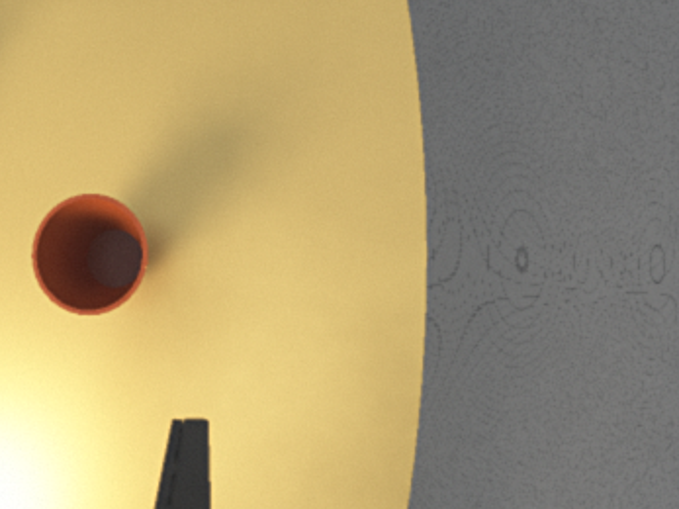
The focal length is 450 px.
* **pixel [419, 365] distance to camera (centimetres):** 37.4
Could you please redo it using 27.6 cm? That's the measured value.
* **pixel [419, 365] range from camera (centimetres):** 27.6
